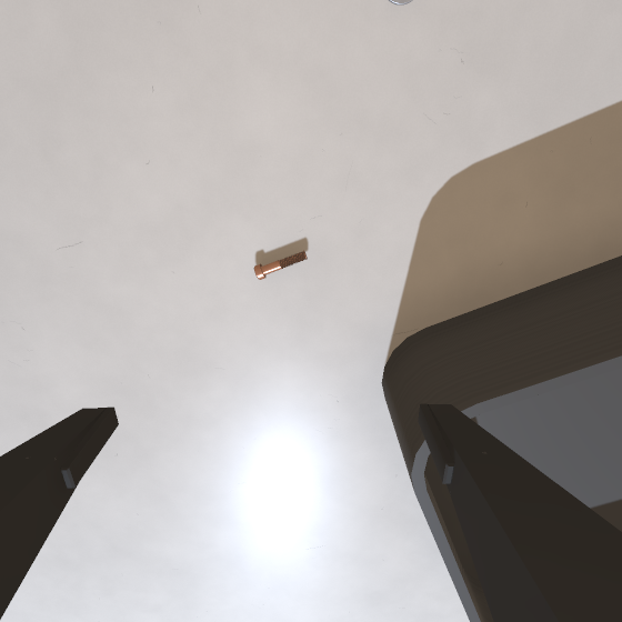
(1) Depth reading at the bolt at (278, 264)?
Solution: Approx. 23.2 centimetres
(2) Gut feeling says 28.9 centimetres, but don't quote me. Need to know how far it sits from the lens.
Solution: Approx. 23.2 centimetres
